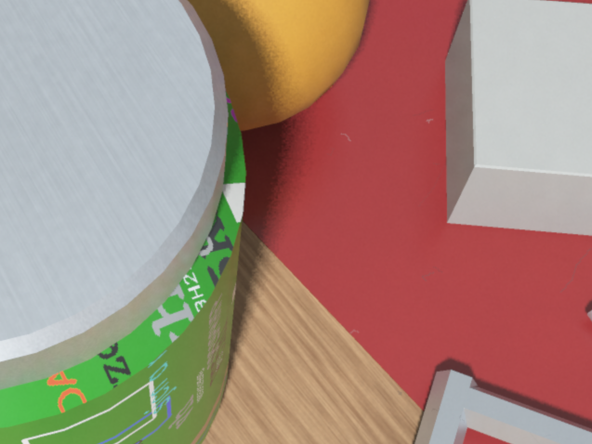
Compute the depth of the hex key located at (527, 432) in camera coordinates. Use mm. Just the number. 247
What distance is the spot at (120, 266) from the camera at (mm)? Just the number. 144
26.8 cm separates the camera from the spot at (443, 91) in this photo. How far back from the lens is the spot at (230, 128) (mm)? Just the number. 160
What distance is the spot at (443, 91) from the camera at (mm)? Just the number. 268
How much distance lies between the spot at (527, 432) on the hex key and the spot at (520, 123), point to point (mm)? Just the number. 64
